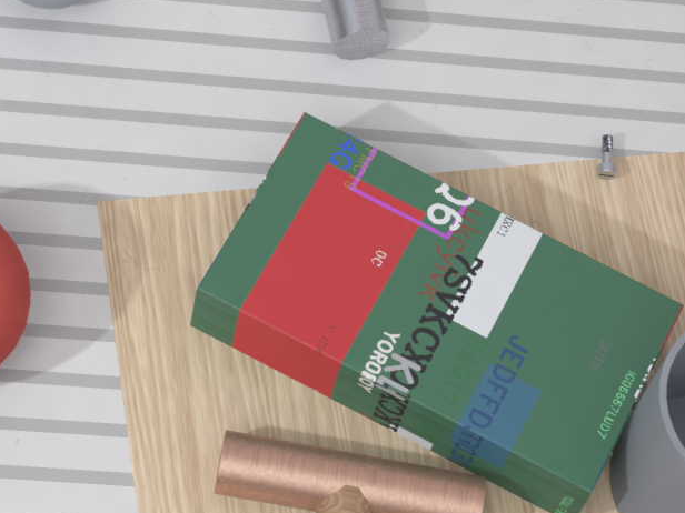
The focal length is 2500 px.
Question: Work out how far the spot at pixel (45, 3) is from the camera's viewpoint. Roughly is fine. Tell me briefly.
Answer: About 112 cm.

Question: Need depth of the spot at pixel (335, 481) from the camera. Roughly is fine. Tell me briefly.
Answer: Estimated at 103 cm.

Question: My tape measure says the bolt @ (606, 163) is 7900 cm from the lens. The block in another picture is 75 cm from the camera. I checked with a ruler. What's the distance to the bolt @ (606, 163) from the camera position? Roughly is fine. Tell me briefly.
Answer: I think there's been a mix-up: it looks like 113 cm, not 7900 cm.

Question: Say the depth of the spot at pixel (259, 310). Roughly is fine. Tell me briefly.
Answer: 105 cm.

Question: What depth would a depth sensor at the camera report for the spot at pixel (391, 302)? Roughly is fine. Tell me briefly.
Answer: Somewhere near 106 cm.

